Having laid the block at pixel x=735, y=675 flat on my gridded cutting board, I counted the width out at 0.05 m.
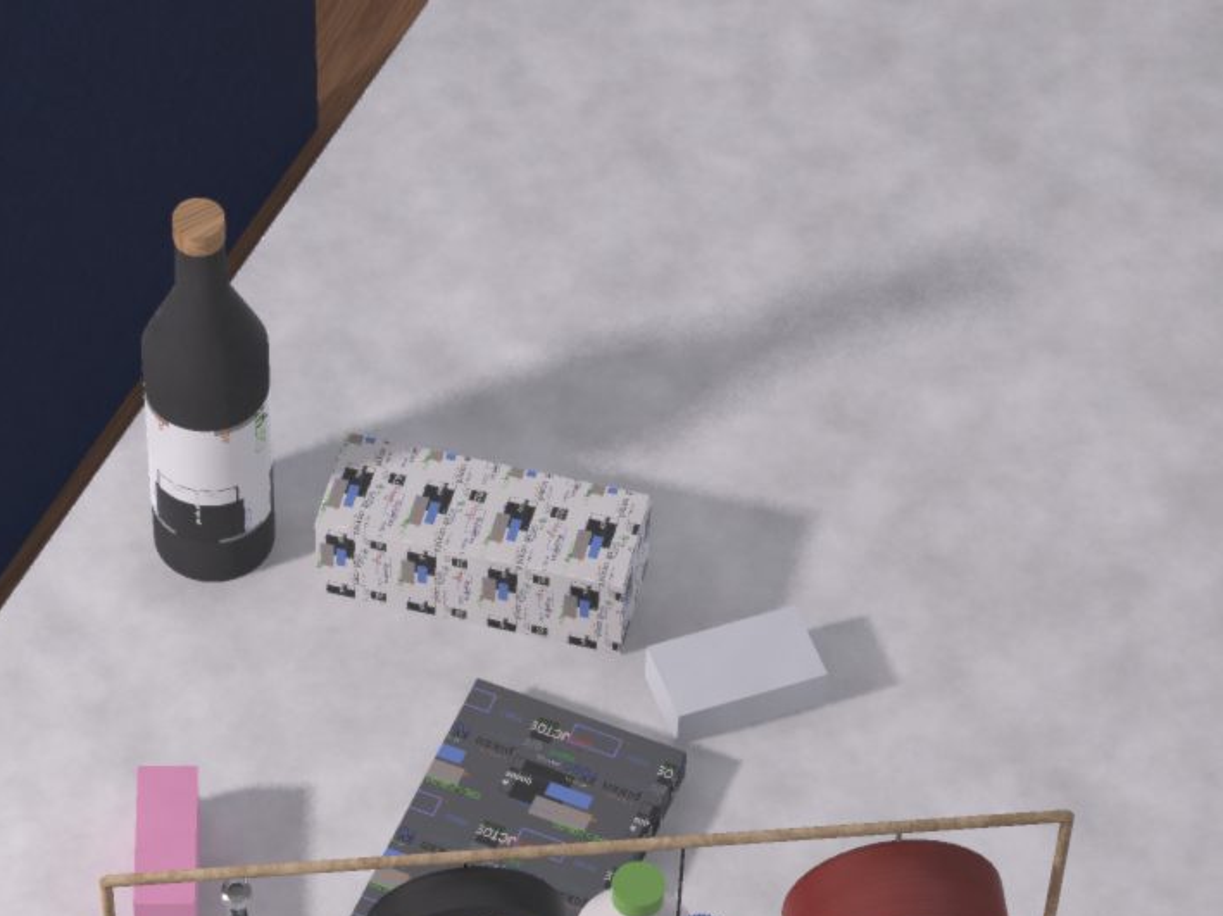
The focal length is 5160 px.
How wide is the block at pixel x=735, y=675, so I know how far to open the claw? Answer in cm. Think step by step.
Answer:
True size ≈ 5.0 cm, as given
No estimate is needed, so the answer is 5.0 cm.
